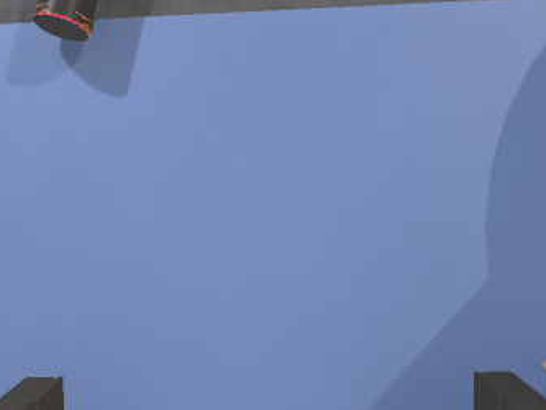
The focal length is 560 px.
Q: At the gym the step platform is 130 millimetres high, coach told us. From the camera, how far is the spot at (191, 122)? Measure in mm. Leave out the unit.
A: 147
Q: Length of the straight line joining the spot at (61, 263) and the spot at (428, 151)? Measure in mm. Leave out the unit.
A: 99
